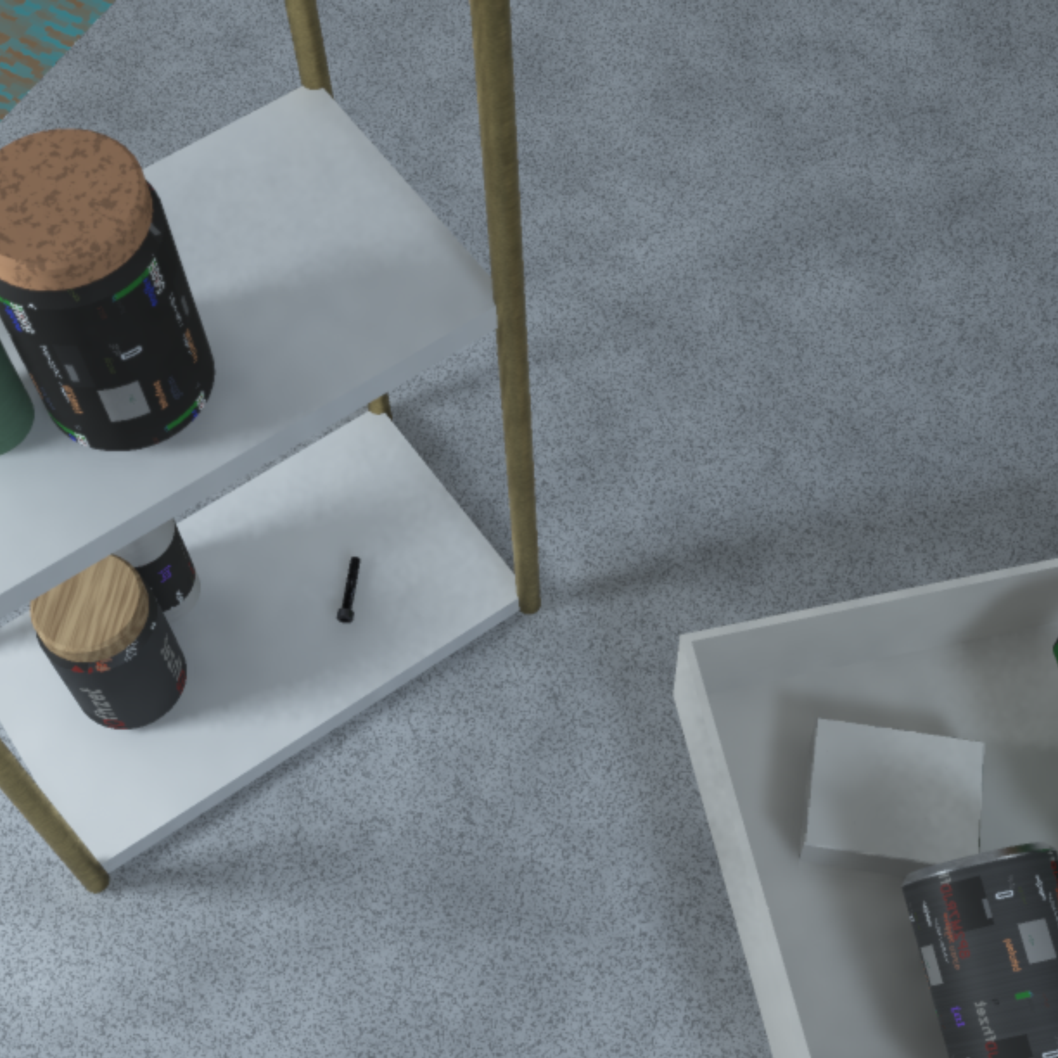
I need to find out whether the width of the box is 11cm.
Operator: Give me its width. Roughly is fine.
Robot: 9cm
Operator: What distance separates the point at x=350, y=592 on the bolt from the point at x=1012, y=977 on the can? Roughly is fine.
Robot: 40cm
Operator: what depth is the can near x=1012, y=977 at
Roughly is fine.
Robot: 74cm
